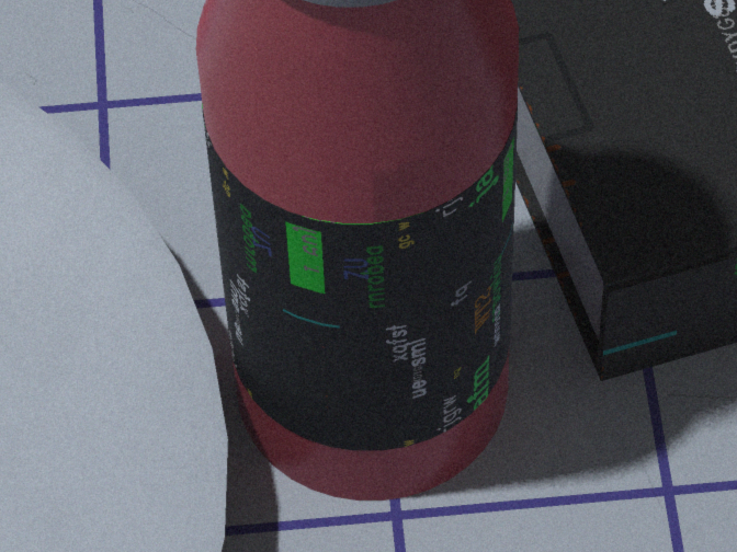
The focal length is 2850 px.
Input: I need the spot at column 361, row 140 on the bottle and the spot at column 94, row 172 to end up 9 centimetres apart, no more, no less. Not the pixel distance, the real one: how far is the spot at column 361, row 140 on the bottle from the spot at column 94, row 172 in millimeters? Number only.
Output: 92
